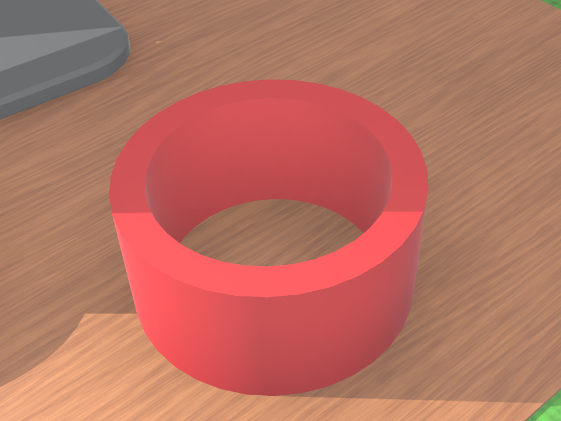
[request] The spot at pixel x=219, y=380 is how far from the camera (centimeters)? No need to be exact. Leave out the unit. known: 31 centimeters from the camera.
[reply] 31
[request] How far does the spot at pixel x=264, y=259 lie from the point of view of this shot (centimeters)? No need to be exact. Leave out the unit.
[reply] 36
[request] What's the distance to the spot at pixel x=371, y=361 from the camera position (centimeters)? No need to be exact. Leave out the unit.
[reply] 32
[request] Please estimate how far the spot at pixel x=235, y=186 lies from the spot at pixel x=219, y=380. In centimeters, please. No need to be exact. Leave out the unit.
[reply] 10
